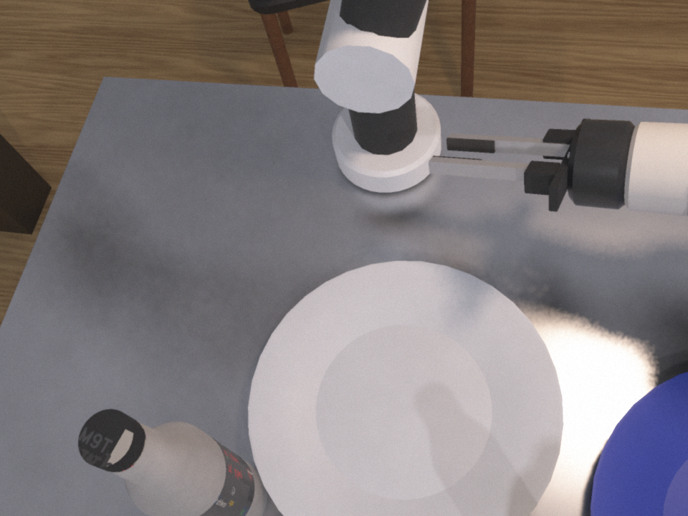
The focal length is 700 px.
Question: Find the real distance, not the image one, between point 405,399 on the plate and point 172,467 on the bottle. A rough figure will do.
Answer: 23 centimeters

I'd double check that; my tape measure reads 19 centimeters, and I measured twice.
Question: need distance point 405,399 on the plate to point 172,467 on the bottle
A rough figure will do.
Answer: 19 centimeters

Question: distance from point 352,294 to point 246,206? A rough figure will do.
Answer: 13 centimeters

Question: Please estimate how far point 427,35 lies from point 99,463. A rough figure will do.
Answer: 133 centimeters

